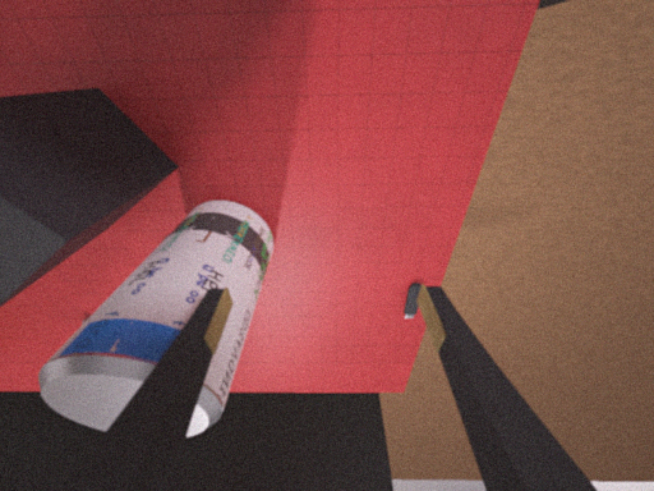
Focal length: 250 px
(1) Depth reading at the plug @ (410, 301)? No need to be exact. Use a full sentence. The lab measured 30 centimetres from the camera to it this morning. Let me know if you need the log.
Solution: The camera sees the plug @ (410, 301) at a depth of 30 centimetres.
